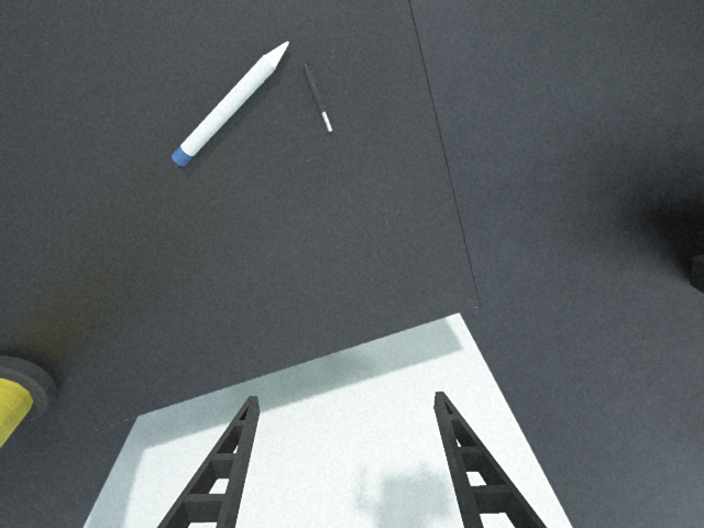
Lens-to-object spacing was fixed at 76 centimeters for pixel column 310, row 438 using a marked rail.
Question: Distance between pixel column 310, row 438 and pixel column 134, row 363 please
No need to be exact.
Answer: around 37 centimeters

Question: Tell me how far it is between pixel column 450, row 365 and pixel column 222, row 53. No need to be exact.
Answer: around 66 centimeters

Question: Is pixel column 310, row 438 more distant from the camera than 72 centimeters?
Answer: yes

